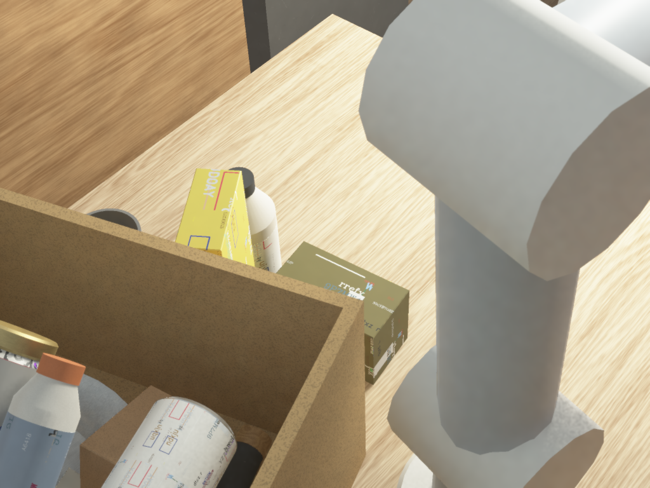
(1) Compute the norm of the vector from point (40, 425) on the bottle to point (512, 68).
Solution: approximately 15.5 inches
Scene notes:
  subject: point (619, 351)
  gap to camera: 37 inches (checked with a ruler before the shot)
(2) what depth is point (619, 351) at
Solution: 37 inches
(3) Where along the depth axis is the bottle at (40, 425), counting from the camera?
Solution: approximately 25.5 inches
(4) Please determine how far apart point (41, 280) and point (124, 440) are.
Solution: approximately 7.7 inches
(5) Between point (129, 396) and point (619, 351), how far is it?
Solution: approximately 18.2 inches
